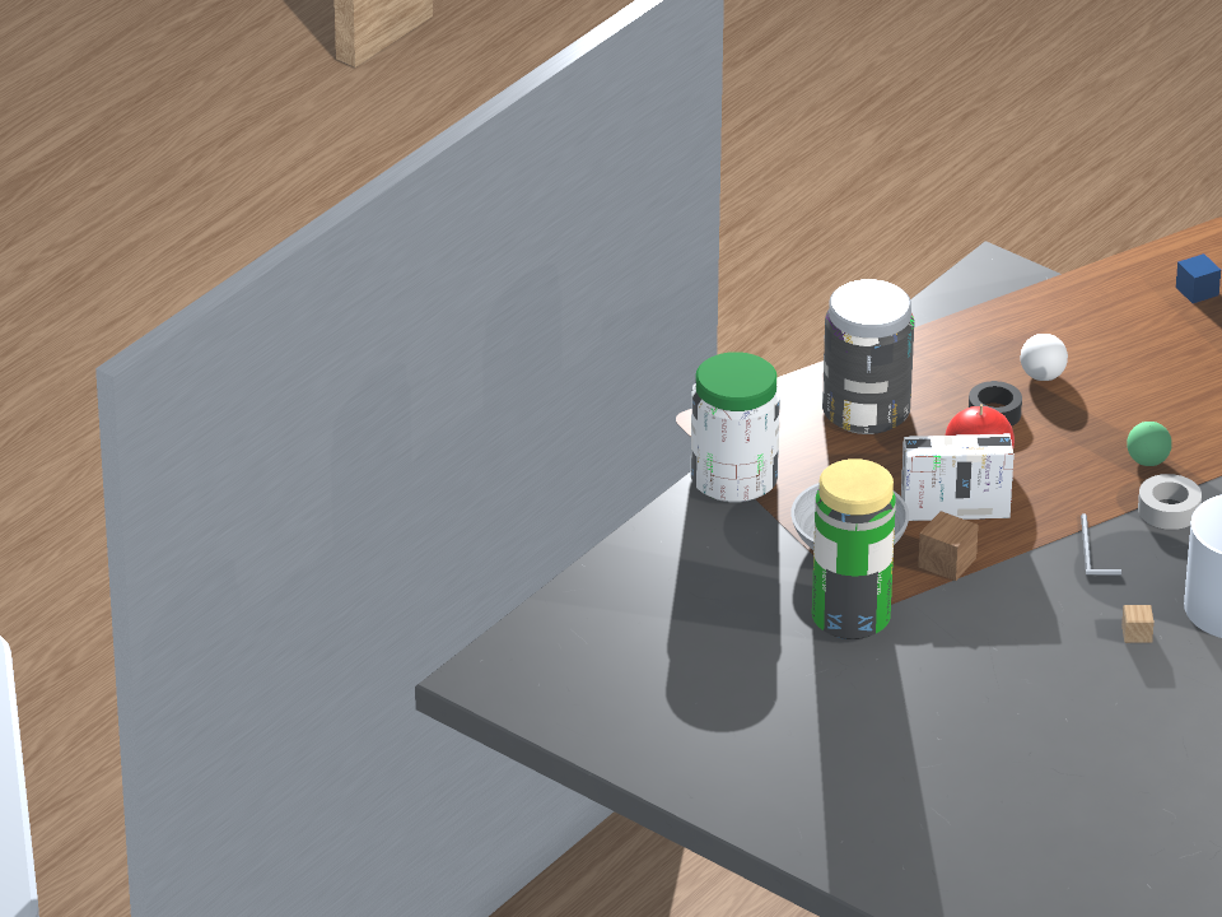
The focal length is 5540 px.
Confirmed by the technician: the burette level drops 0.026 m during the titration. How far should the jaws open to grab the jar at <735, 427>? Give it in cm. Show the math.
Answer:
Depth ≈ 480.9 cm
Edge pixels: (691, 427), (778, 427)
Apparent span = 778 − 691 = 87 px
True span = depth × apparent span / focal length = 480.9 × 87 / 5540 = 7.6 cm
